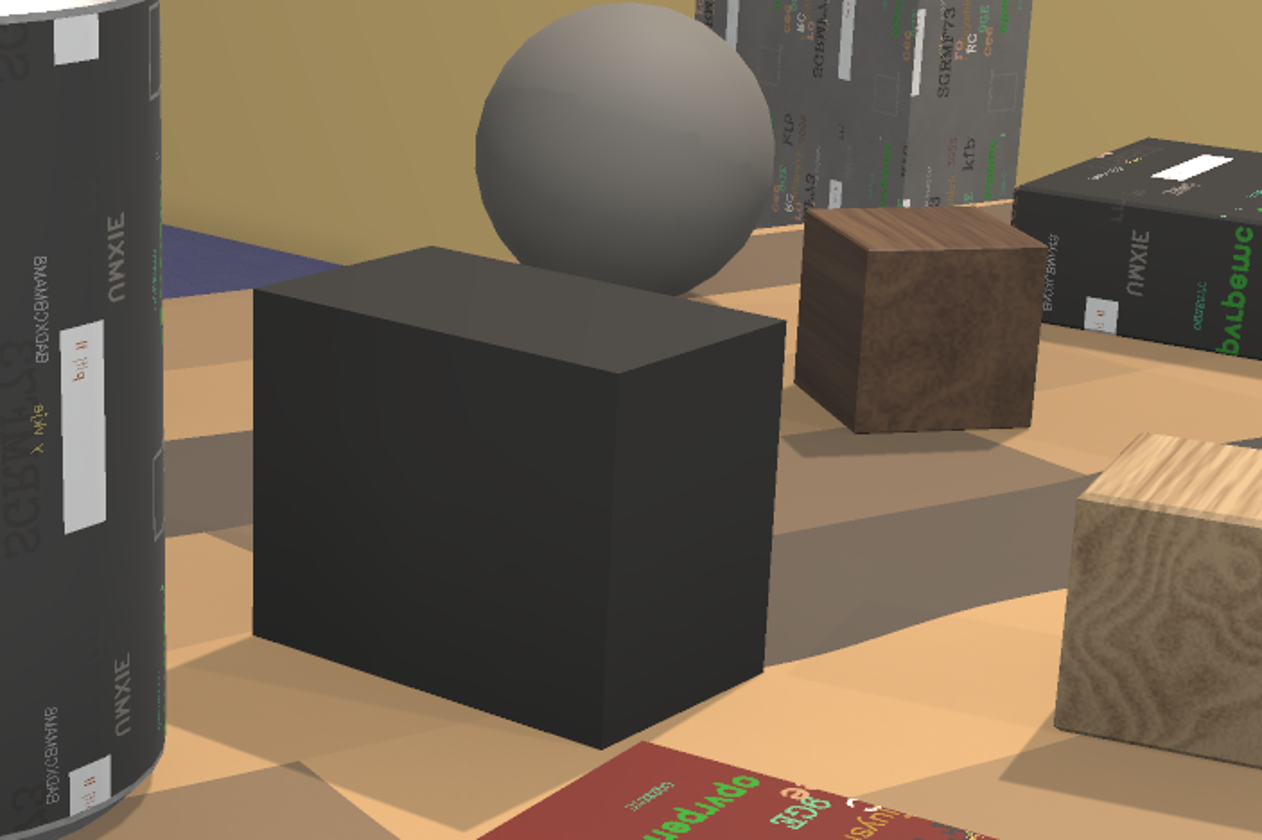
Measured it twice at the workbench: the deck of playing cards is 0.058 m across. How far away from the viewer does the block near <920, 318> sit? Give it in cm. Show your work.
Physical size: about 4.8 cm
Edge pixels: (800, 312), (1040, 328)
Size in pixels = sqrt((1040 - 800)^2 + (328 - 312)^2) = 241 px
Focal length: about 2840 px
Depth = focal length * physical size / size in pixels = 2840 * 4.8 / 241 = 56.6 cm
